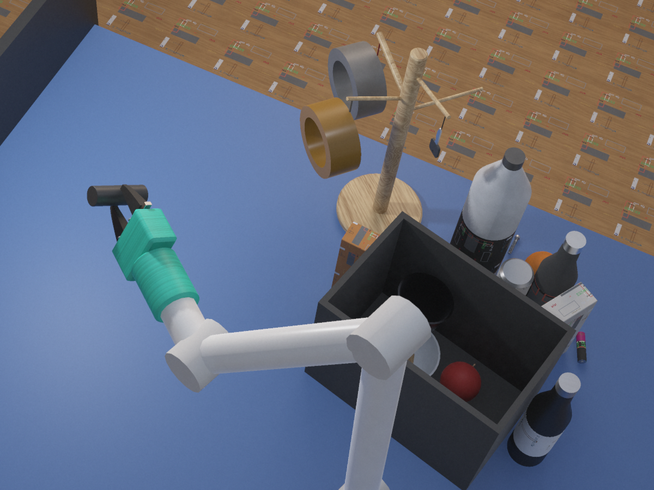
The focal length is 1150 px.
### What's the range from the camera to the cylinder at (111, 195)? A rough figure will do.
The range from the camera to the cylinder at (111, 195) is 1.5 meters.

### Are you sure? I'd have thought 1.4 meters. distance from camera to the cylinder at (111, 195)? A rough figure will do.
The z-distance from the camera to the cylinder at (111, 195) is 1.5 meters.

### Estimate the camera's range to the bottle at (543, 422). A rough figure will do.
The camera is separated from the bottle at (543, 422) by 1.6 meters.

